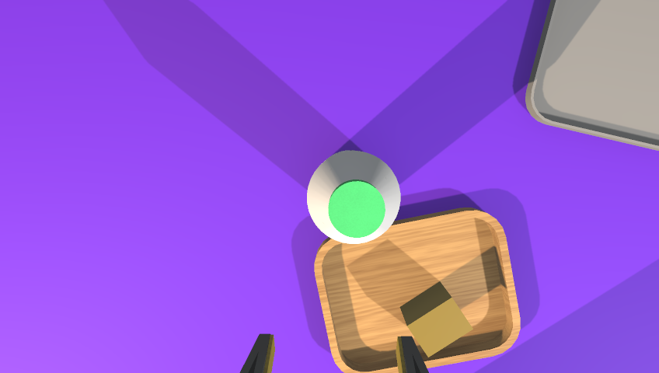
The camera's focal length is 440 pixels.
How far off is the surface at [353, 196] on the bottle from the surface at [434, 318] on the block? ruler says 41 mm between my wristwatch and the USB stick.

Approximately 194 mm.

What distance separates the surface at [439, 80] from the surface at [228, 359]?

~333 mm

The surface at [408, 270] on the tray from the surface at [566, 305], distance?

About 154 mm.

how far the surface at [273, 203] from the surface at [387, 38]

That's roughly 185 mm.

